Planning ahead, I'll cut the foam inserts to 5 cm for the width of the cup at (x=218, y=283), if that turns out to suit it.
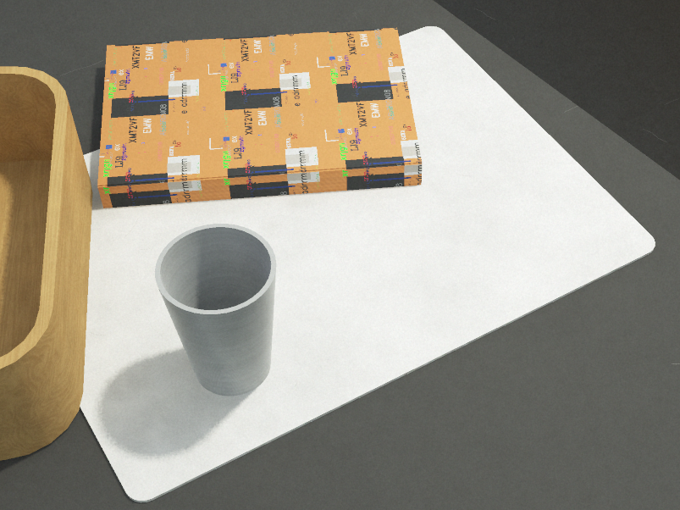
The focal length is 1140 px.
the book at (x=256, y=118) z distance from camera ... 84 cm
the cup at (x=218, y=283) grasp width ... 6 cm
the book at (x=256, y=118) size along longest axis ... 23 cm
